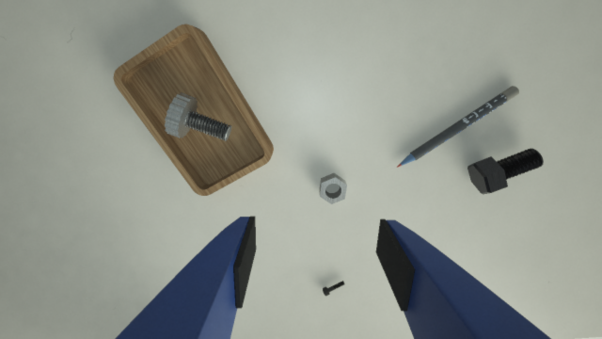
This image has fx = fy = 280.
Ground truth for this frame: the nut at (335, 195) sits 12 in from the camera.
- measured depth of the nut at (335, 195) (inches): 12
